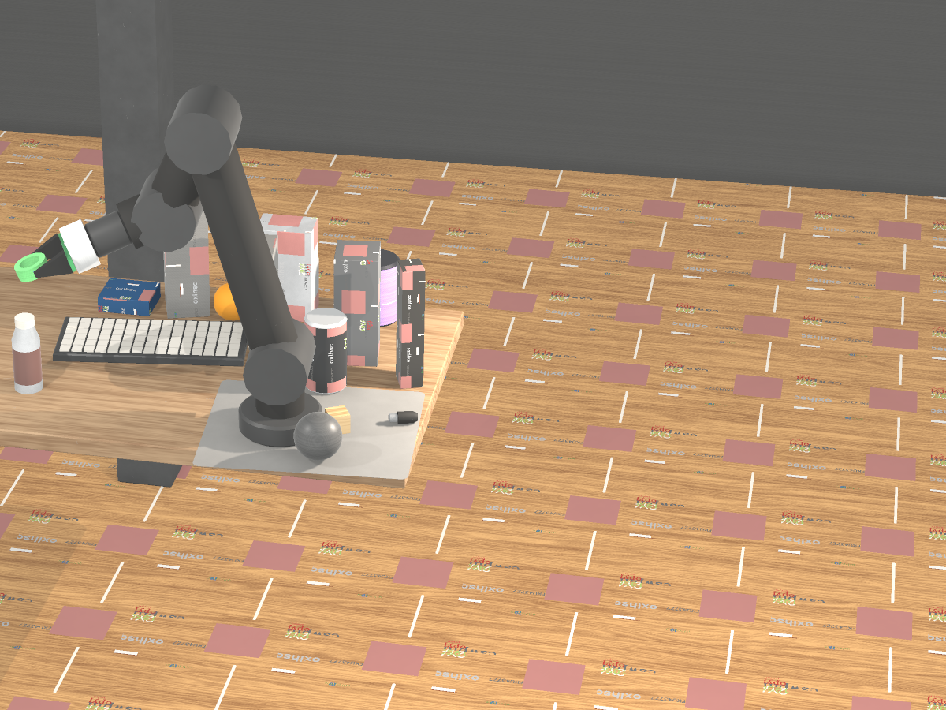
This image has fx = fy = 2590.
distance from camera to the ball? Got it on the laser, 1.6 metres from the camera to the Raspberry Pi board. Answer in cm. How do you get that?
True size ≈ 6.9 cm
Edge pixels: (294, 436), (341, 436)
Size in pixels = 341 − 294 = 47 px
Depth = focal length × true size / size in pixels = 2590 × 6.9 / 47 = 380.2 cm
